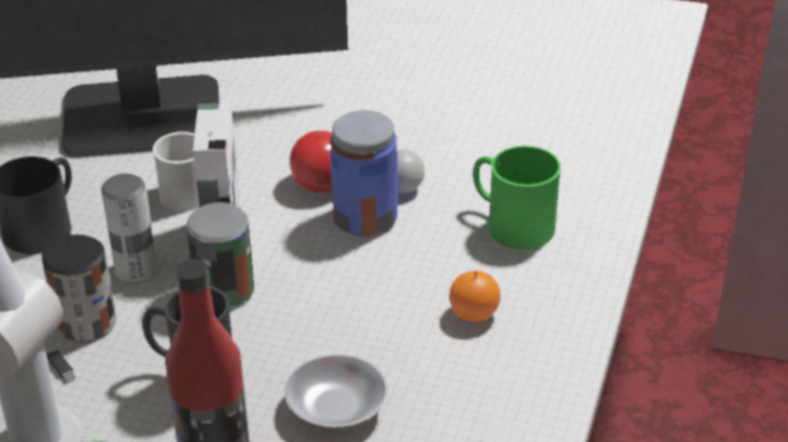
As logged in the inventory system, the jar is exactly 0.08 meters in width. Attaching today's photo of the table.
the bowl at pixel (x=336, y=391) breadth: 0.11 meters.
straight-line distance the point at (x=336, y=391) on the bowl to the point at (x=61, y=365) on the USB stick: 0.32 meters.
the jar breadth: 0.08 meters.
